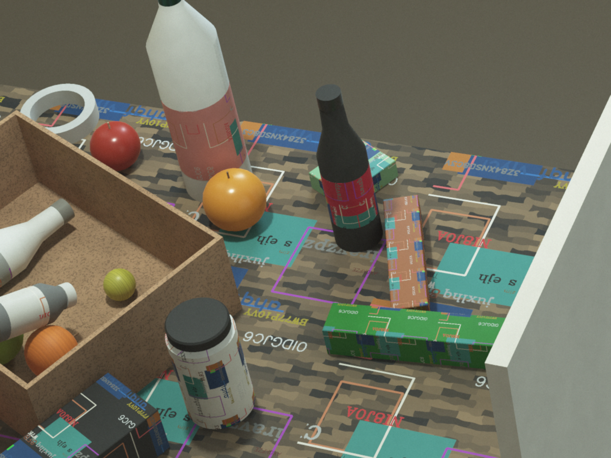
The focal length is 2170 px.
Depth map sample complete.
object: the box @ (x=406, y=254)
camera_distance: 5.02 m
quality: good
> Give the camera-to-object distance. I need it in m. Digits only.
5.02
